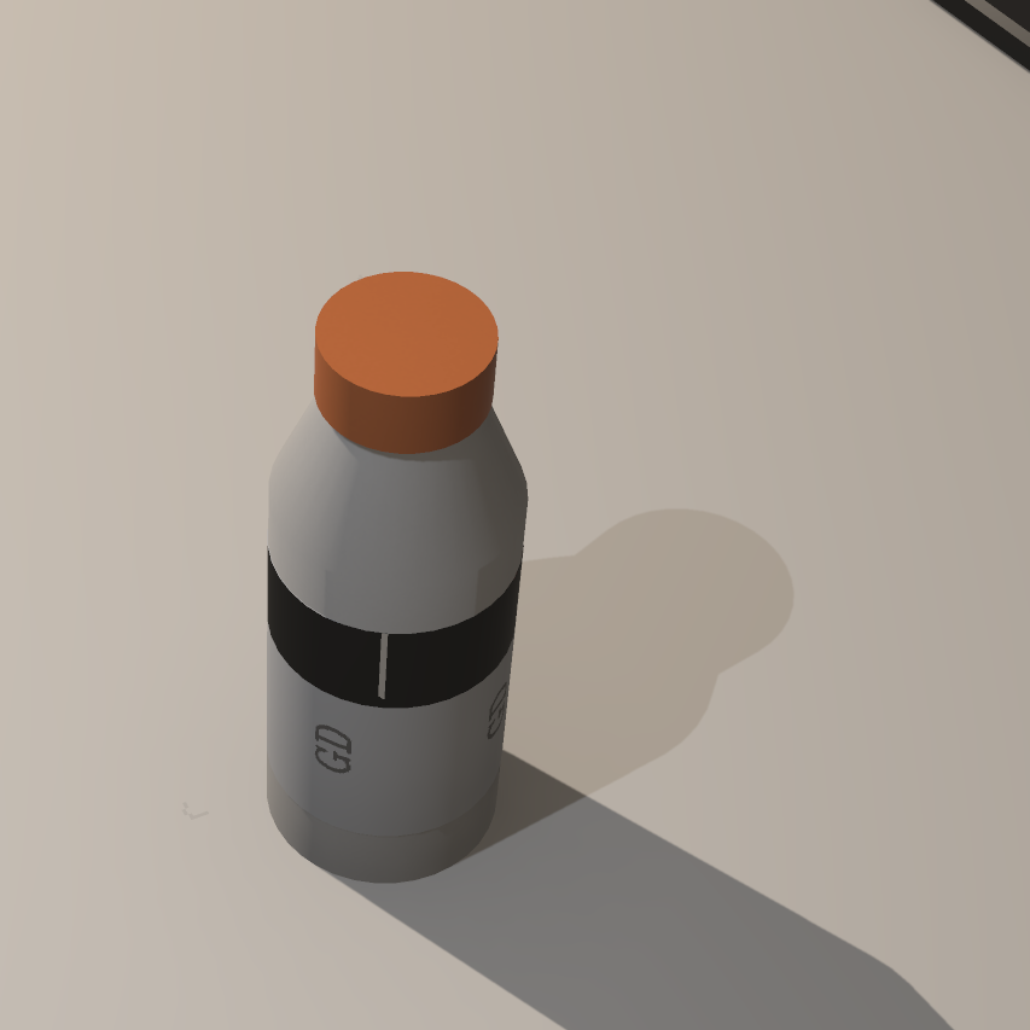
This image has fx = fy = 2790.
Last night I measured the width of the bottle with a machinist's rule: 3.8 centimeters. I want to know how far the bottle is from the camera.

Approx. 40.7 centimeters

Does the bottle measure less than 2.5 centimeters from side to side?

No

